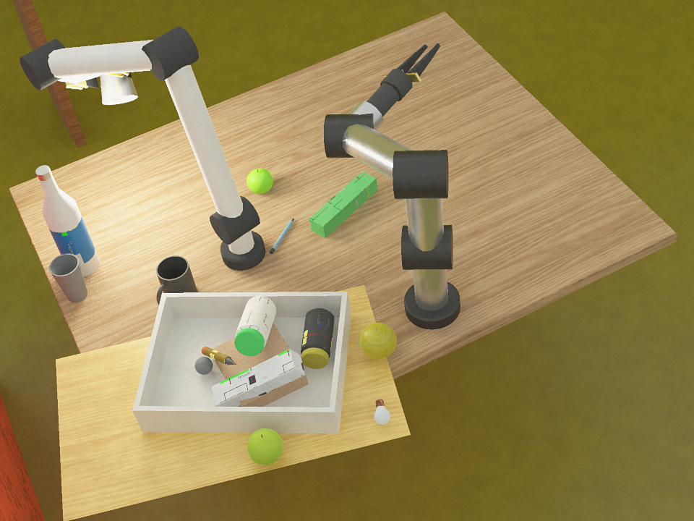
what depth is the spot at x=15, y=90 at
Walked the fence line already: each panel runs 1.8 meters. 4.02 meters
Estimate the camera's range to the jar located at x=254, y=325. 2.18 meters
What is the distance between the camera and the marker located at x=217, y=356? 2.21 meters
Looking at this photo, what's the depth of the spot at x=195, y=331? 2.36 meters
